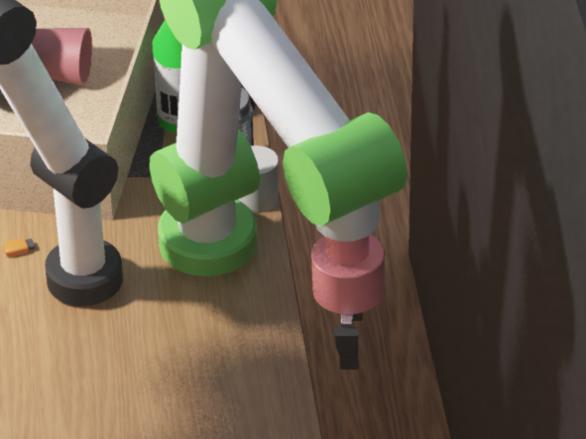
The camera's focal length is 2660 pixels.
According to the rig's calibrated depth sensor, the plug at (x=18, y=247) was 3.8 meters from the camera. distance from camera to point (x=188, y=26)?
3.43 meters

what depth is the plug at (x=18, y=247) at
3.8 meters

